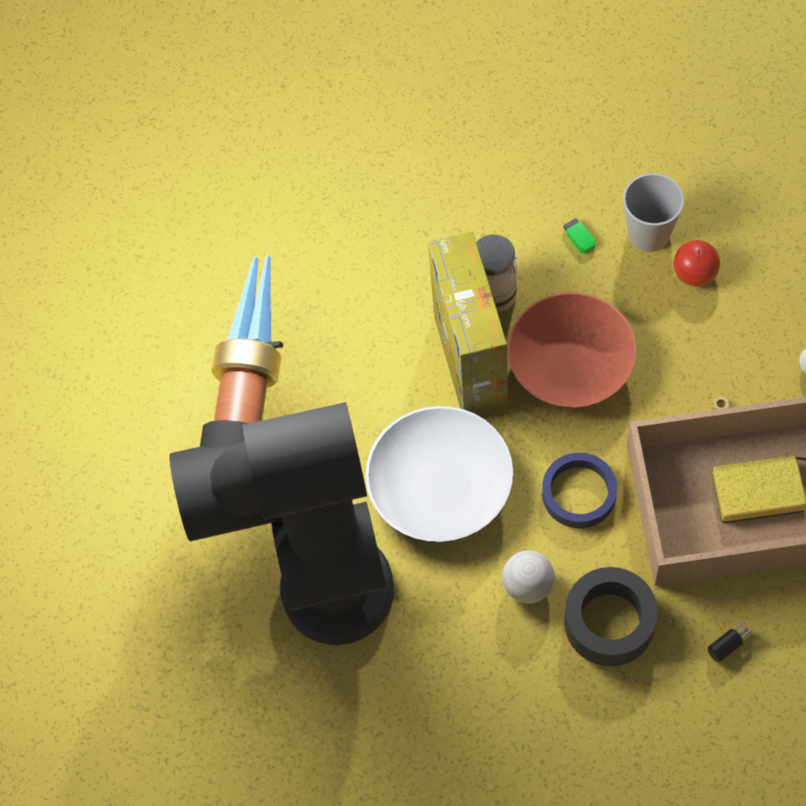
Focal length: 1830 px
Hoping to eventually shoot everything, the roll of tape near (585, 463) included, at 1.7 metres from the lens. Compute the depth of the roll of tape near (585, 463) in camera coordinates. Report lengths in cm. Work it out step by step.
Actual size ~ 9.7 cm
Endpoints: (542, 490), (616, 490)
Apparent size = 616 - 542 = 74 px
Depth = focal length * actual size / apparent size = 1830 * 9.7 / 74 = 239.9 cm
